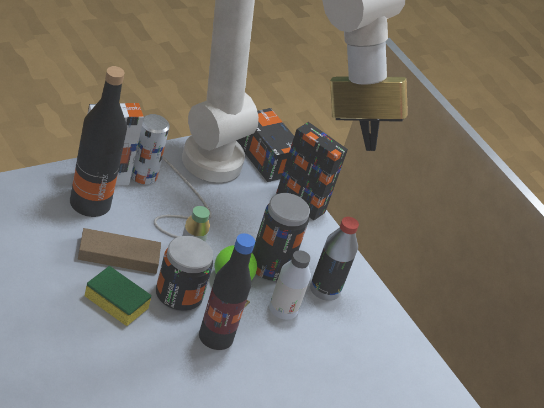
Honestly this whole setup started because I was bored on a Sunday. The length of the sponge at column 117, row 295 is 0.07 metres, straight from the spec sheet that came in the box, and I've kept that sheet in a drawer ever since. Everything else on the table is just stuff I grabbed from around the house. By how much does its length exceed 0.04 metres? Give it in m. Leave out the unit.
0.03
